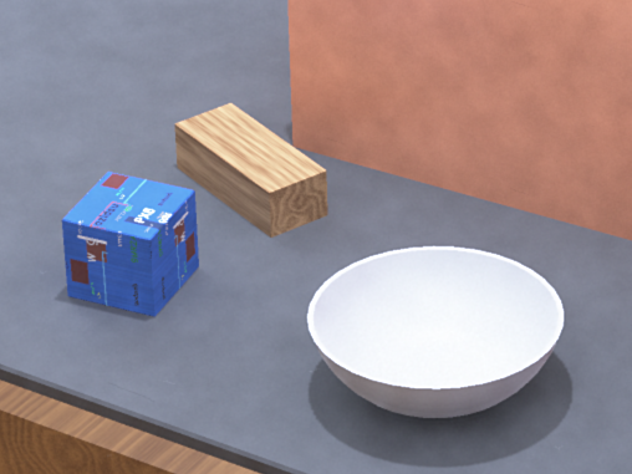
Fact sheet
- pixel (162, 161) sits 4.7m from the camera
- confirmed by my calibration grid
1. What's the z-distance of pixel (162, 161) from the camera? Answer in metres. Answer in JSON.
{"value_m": 4.7}
